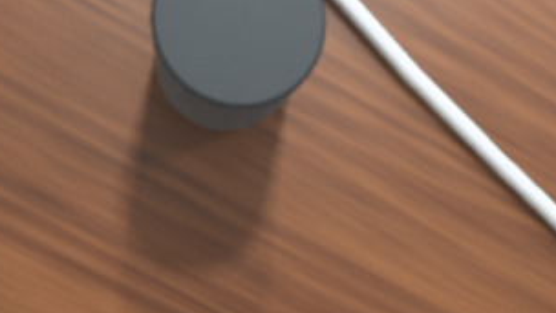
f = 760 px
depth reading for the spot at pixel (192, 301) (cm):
19.2
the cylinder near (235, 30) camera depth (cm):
15.2
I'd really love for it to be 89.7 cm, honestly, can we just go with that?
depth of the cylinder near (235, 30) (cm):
15.2
